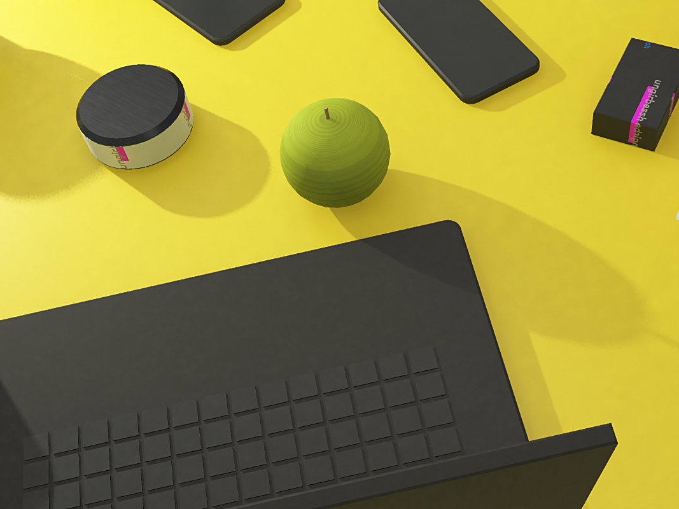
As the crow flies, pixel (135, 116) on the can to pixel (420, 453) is 33.9 centimetres.
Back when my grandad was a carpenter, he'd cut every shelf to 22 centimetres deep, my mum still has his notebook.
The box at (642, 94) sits 71.8 centimetres from the camera.
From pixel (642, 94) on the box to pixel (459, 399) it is 26.7 centimetres.
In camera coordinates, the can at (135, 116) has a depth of 75.7 centimetres.
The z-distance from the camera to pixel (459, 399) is 61.3 centimetres.
